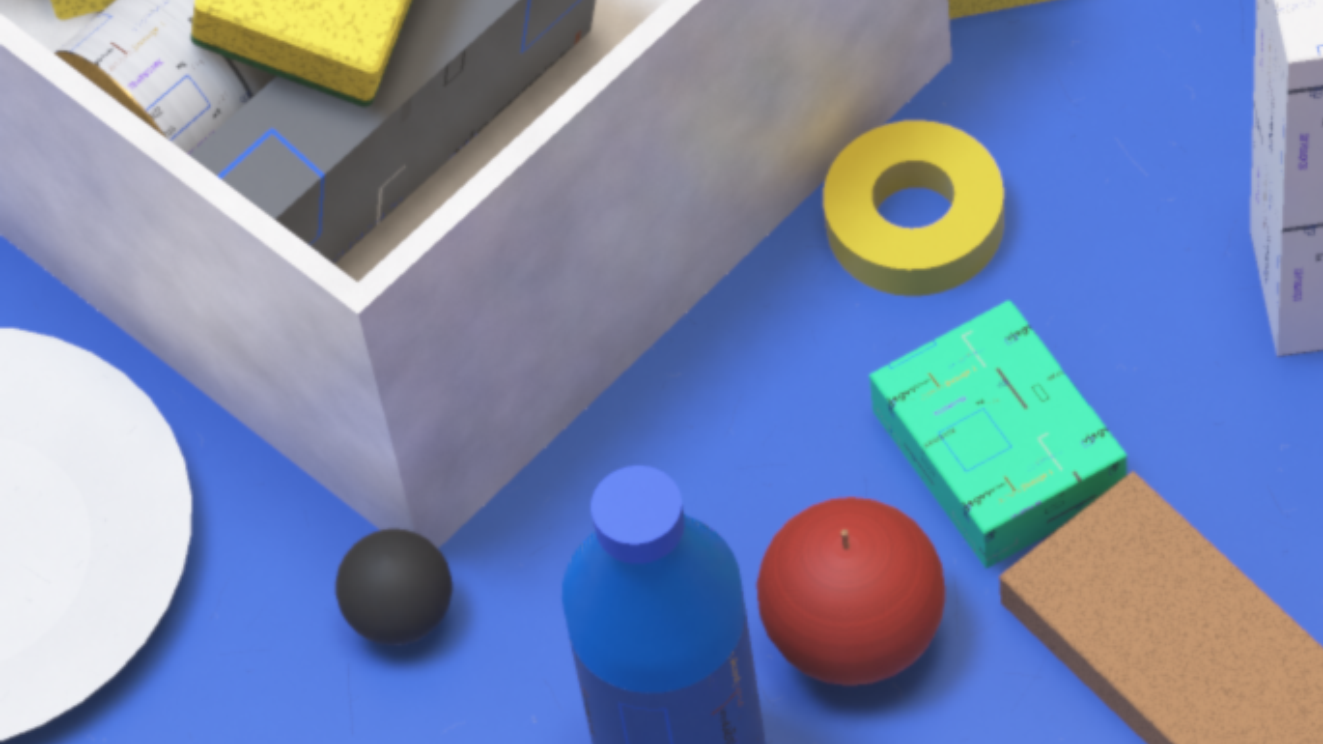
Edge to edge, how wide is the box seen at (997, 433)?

roughly 7cm

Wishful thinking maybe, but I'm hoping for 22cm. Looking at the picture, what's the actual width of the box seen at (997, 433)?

The box seen at (997, 433): about 7cm.

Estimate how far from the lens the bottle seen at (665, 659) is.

It's about 161cm away.

